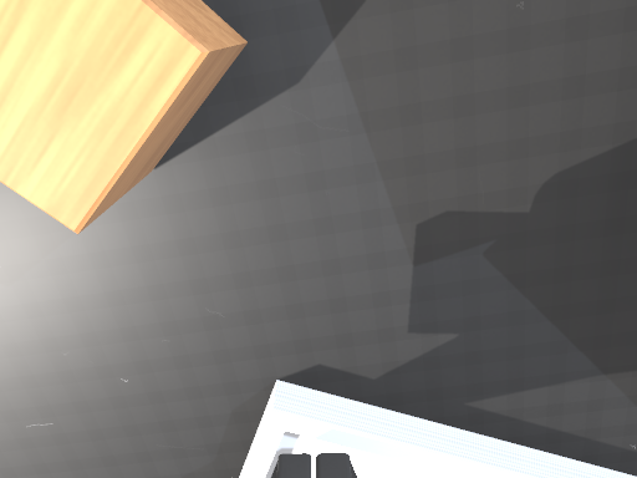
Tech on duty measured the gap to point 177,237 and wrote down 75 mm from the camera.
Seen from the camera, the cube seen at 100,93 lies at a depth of 43 mm.
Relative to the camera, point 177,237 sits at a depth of 75 mm.
